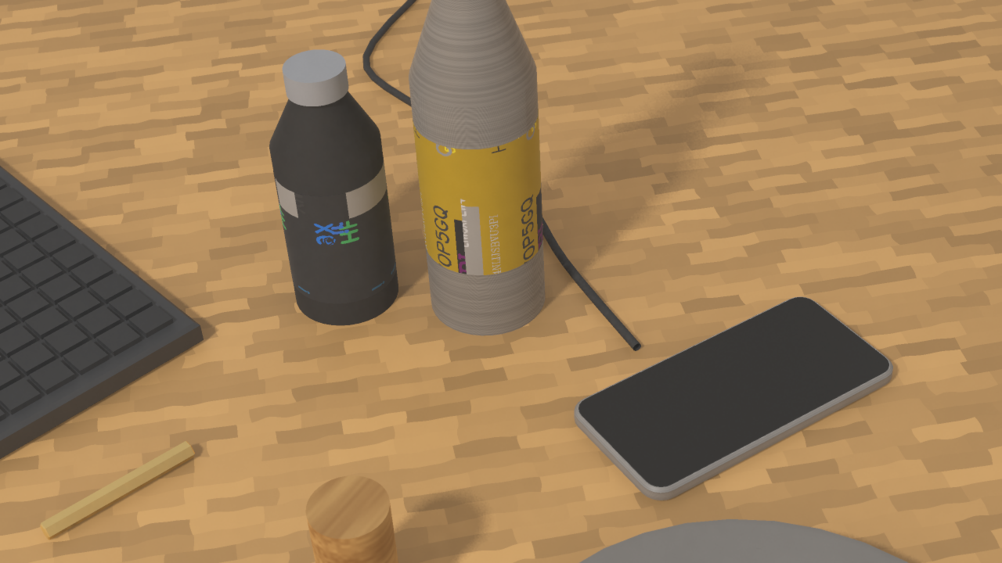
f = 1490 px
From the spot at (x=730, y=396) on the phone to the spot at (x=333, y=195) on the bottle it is 21.3 cm.
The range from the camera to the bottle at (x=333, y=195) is 71.8 cm.
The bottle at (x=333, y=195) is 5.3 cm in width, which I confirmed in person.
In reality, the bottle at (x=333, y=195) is 5.3 cm wide.
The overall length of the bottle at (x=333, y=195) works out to 14.5 cm.
